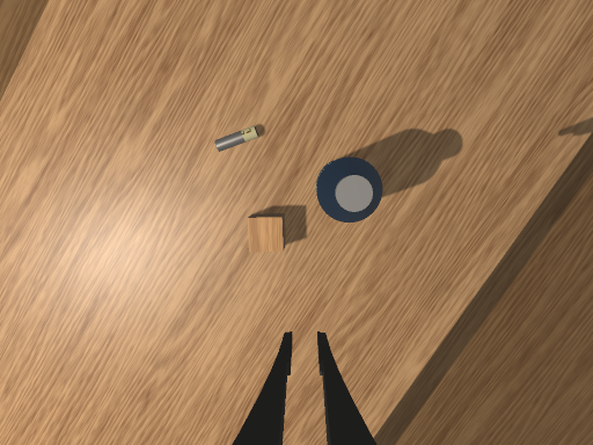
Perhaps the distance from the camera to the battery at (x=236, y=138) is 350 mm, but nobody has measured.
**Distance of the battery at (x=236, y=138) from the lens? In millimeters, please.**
478 mm

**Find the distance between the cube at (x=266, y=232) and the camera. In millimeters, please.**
466 mm

